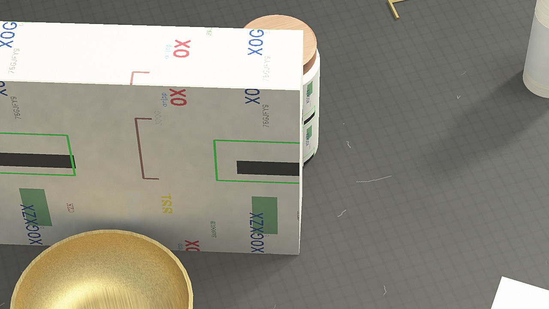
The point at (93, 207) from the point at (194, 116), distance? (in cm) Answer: 13.5 centimetres.
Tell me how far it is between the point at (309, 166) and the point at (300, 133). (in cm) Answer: 15.3 centimetres.
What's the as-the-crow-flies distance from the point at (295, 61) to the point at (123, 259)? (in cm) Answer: 22.2 centimetres.
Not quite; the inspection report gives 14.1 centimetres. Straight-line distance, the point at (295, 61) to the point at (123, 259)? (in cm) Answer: 14.1 centimetres.
